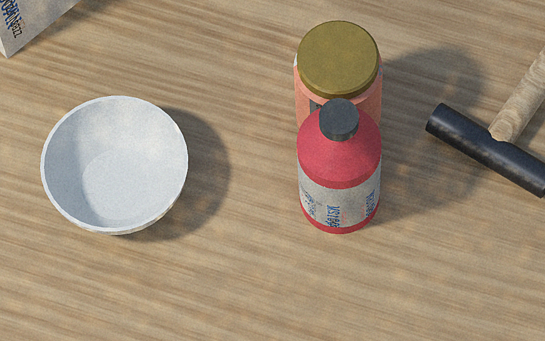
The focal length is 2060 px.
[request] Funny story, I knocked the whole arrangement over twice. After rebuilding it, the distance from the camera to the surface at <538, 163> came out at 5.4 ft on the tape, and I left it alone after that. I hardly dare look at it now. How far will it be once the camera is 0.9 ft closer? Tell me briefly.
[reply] Going by the figure you gave, it's 4.5 ft.
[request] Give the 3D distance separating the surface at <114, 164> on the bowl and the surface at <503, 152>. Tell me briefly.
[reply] It comes to 1 ft.
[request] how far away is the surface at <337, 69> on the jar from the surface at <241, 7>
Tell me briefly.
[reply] It comes to 0.6 ft.
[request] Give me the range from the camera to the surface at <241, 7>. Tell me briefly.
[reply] It's 5.7 ft away.
